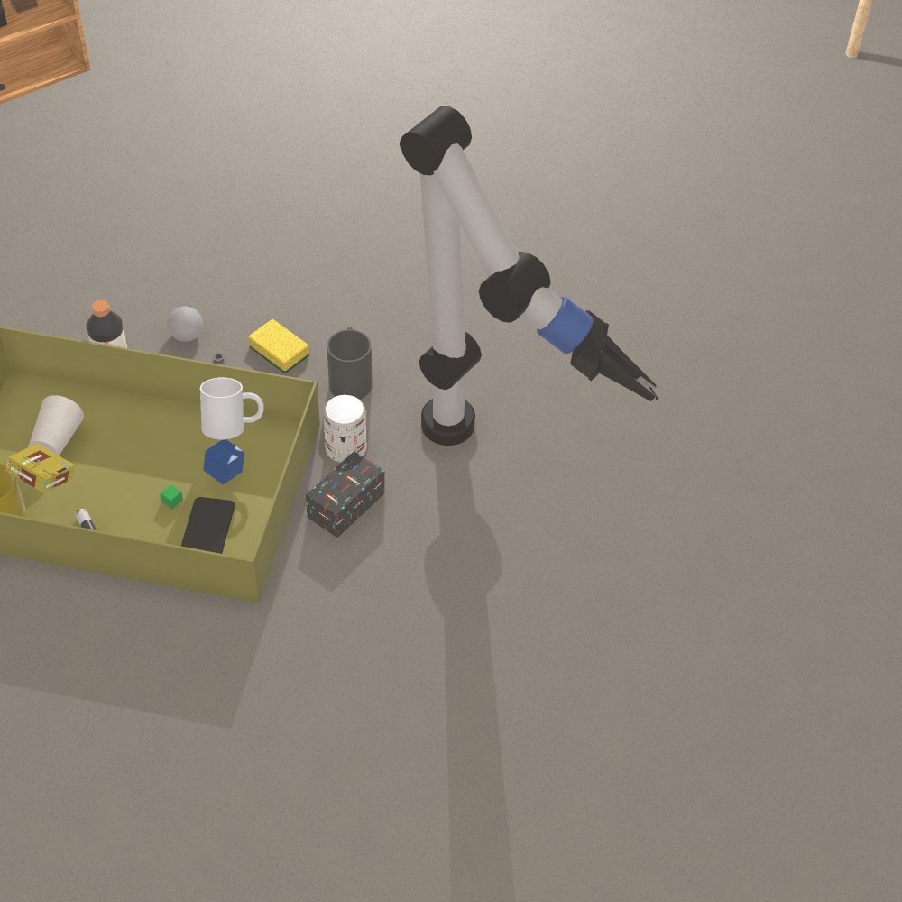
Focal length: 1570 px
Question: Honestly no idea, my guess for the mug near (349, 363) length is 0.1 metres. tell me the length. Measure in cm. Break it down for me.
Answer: Distance from the camera ≈ 288.2 cm
Edge pixels: (348, 326), (350, 394)
Apparent size = sqrt((350 - 348)^2 + (394 - 326)^2) = 68 px
Physical size = distance from the camera * apparent size / focal length = 288.2 * 68 / 1570 = 12.5 cm
